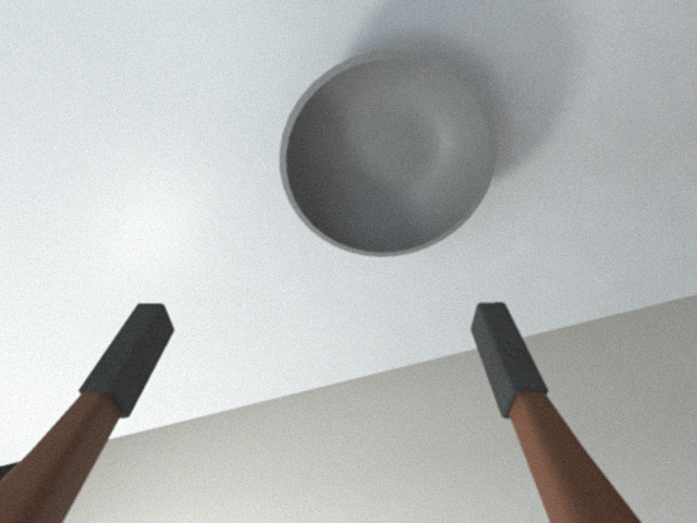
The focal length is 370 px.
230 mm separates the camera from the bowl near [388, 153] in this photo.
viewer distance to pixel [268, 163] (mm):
241
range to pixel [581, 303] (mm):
314
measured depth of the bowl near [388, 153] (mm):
230
